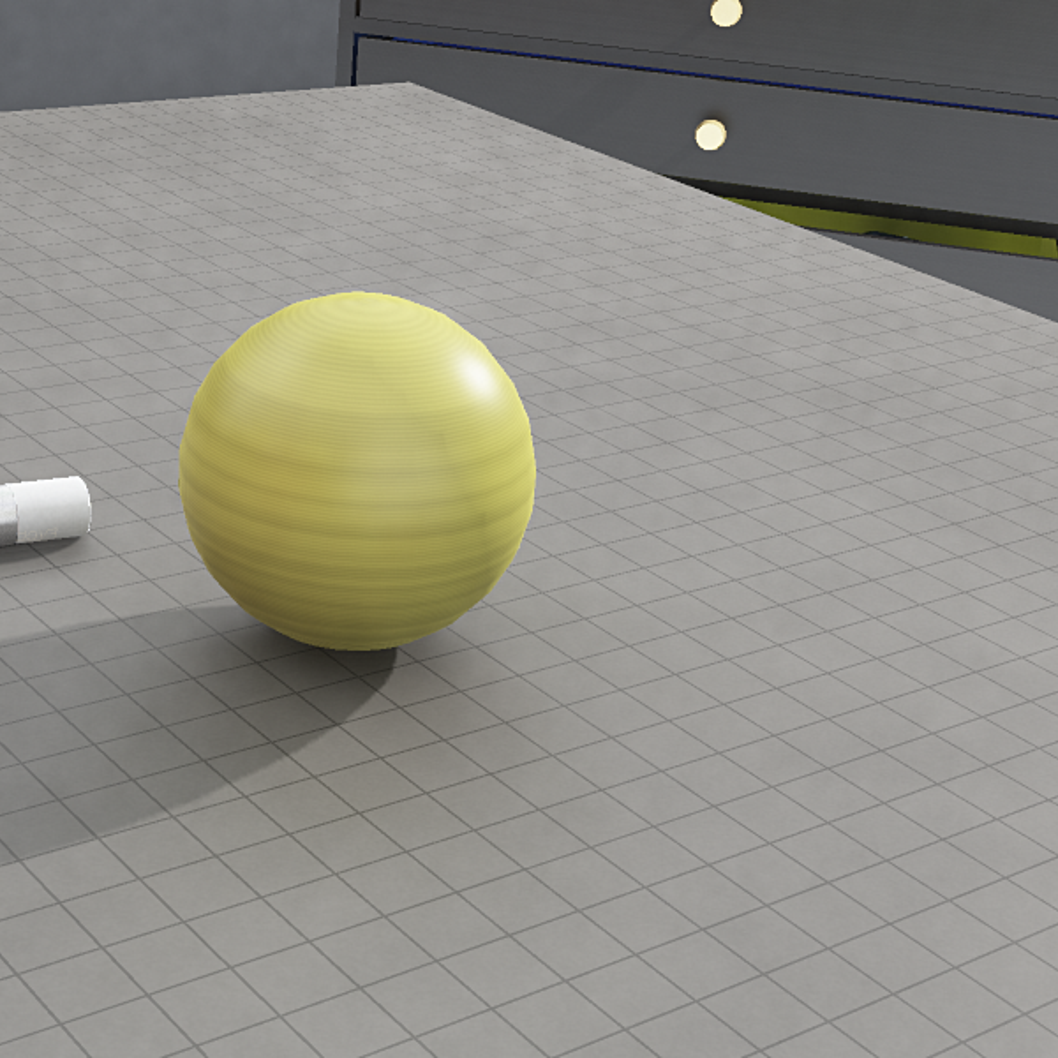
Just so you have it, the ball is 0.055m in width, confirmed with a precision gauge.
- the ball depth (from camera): 0.326m
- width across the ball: 0.055m
